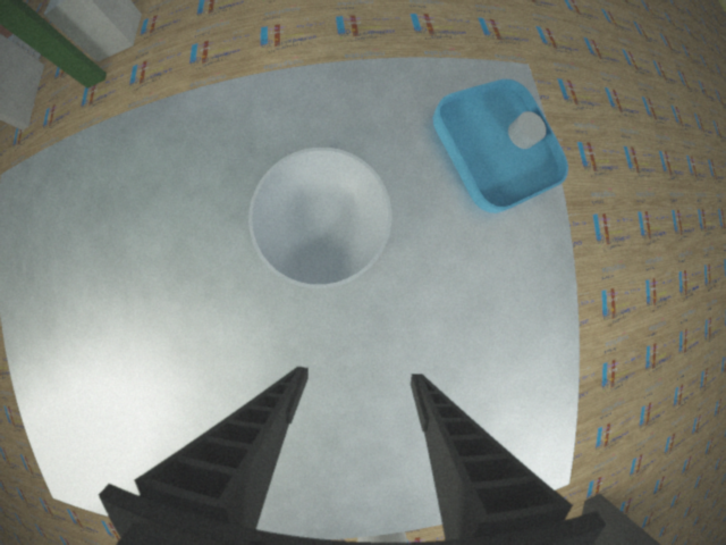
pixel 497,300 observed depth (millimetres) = 291
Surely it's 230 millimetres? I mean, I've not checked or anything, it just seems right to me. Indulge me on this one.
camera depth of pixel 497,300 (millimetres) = 291
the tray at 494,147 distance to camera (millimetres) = 289
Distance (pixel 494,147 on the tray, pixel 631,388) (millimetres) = 1378
